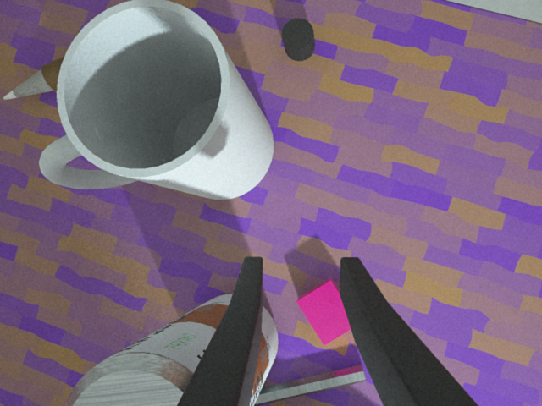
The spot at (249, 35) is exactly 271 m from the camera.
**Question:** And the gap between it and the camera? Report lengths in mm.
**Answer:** That 271 m doesn't fit this picture. I'd estimate 271 mm.

